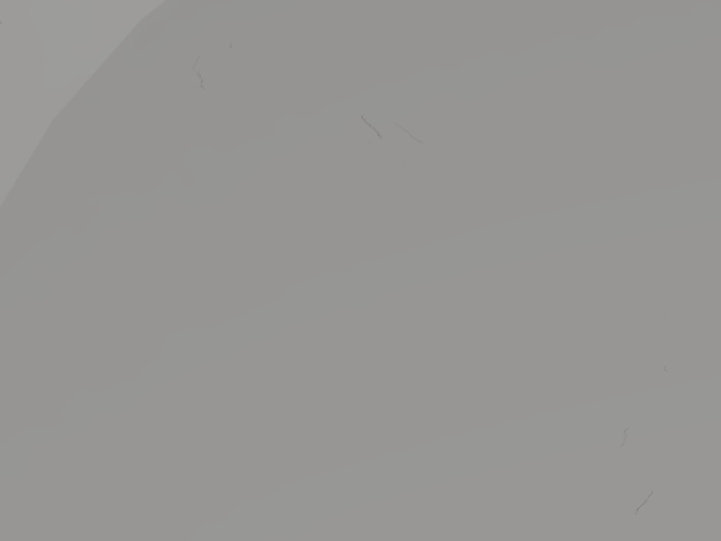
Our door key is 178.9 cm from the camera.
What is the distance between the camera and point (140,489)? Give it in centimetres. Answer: 37.9 centimeters
